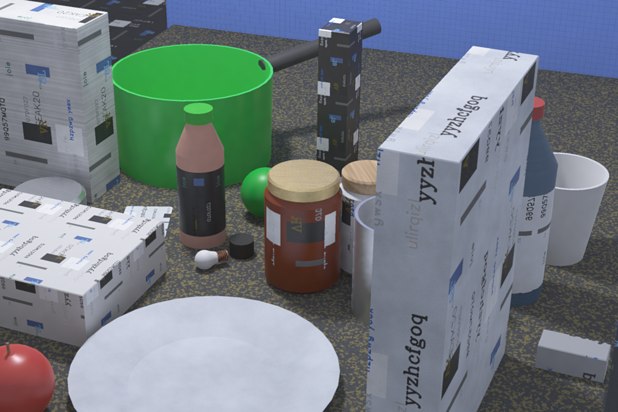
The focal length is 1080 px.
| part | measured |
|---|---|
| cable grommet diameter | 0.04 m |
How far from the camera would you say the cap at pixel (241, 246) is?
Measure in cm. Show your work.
Physical size ≈ 2.6 cm
Edges: (229, 246), (253, 246)
Size in the image = 253 − 229 = 24 px
Depth = focal length × physical size / size in the image = 1080 × 2.6 / 24 = 117.0 cm
